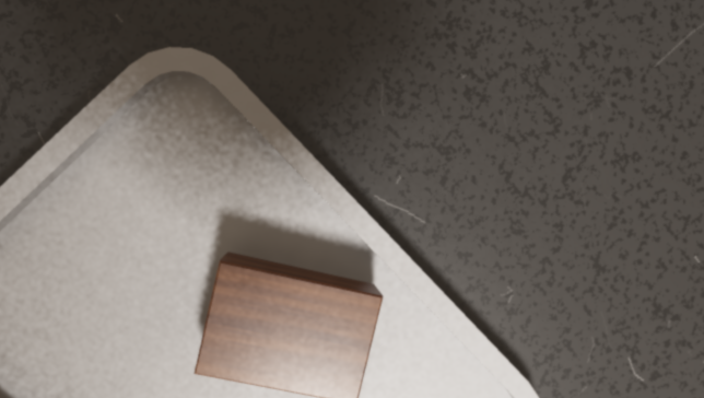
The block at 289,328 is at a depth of 16.7 centimetres.
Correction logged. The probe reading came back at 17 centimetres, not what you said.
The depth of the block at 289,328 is 17 centimetres.
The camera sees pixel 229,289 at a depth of 16.8 centimetres.
